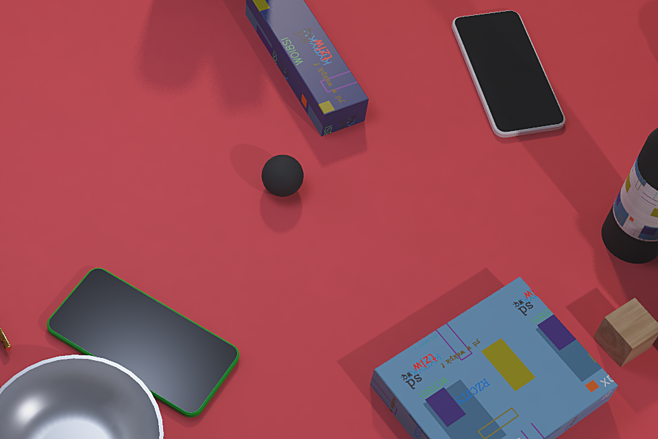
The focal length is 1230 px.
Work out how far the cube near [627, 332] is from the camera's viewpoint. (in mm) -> 1080 mm.
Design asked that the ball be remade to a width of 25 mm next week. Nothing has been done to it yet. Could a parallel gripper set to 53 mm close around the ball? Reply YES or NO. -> YES.
